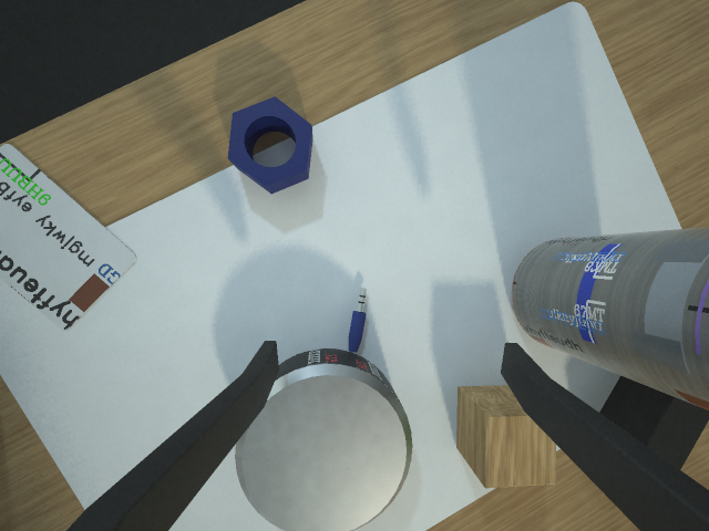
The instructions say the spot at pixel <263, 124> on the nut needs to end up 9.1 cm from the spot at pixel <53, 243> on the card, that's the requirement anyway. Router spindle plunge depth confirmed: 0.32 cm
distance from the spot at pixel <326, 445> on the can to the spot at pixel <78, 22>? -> 115.8 cm
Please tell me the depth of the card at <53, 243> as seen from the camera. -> 17.3 cm
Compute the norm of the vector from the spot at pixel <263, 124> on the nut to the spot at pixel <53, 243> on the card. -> 12.5 cm
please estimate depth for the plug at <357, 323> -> 18.3 cm
